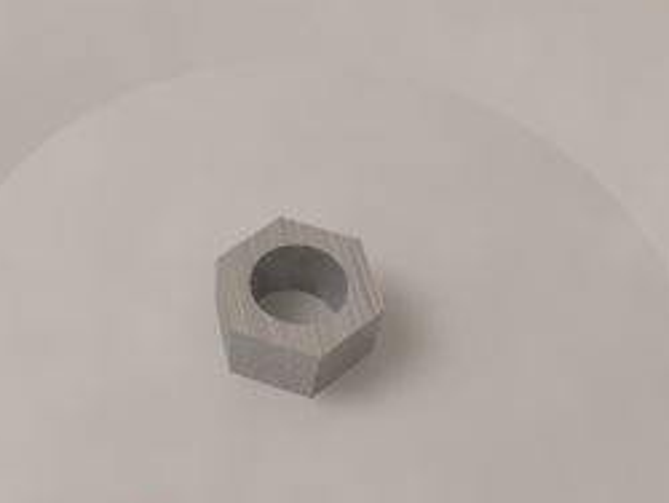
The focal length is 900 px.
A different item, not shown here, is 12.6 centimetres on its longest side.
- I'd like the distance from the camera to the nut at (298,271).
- 16.3 centimetres
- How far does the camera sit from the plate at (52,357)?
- 15.2 centimetres
